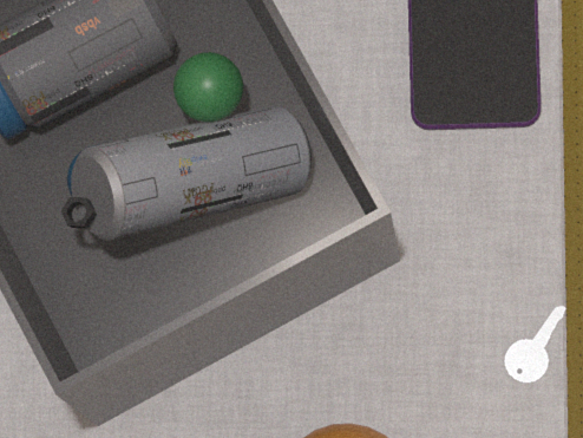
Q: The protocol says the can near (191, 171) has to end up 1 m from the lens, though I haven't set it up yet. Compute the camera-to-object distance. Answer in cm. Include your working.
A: Actual span ~ 5.1 cm
Opposite edges: (180, 128), (202, 216)
Apparent span = sqrt((202 - 180)**2 + (216 - 128)**2) = 91 px
Focal length ~ 2930 px
Distance = focal length * actual span / apparent span = 2930 * 5.1 / 91 = 164.2 cm
